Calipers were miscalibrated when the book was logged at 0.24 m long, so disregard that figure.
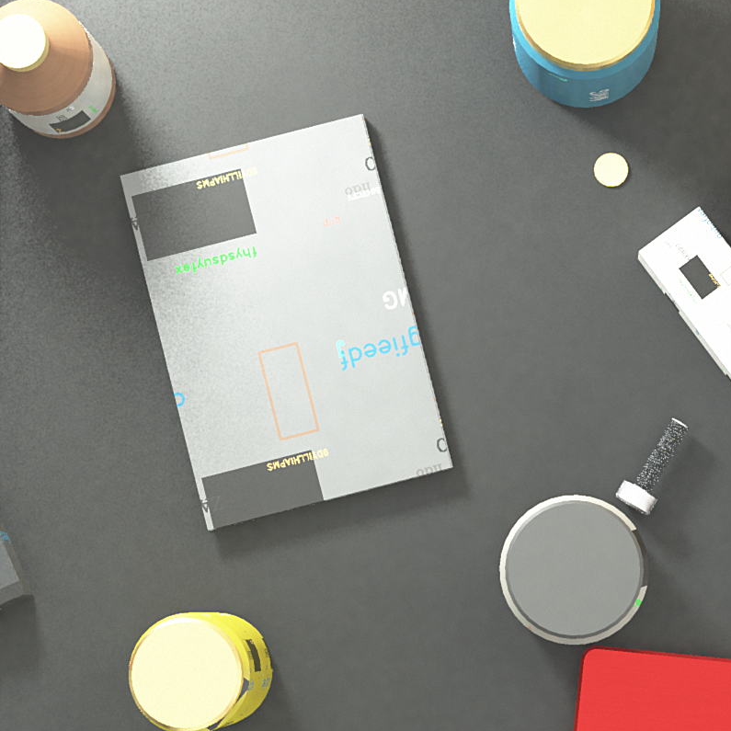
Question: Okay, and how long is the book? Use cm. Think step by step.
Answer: Depth: about 182.9 cm
Edge pixels: (240, 145), (330, 499)
Size in pixels = sqrt((330 - 240)^2 + (499 - 145)^2) = 365 px
Focal length: about 3080 px
True size = depth * size in pixels / focal length = 182.9 * 365 / 3080 = 21.7 cm
